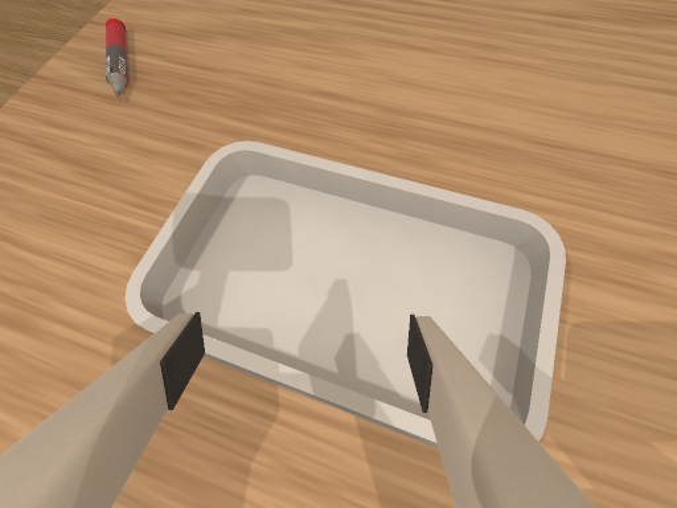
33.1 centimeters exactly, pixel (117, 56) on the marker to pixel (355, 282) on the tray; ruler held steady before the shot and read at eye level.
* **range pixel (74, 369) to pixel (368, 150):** 27.1 centimeters
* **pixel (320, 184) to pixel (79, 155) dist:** 22.4 centimeters
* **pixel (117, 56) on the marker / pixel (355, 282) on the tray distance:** 33.1 centimeters
